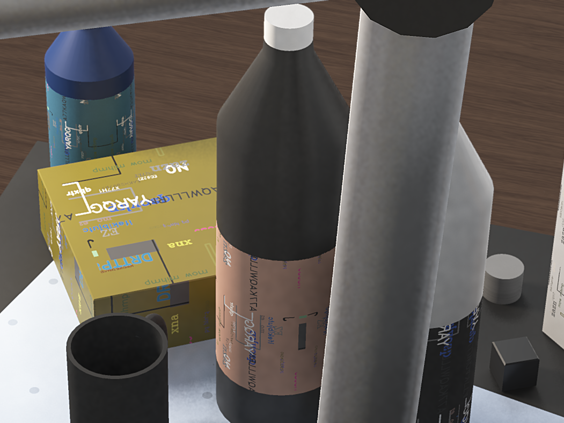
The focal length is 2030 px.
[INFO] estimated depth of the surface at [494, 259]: 5 ft.
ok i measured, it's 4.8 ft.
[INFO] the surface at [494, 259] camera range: 4.8 ft.
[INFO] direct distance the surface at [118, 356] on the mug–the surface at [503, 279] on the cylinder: 1 ft.
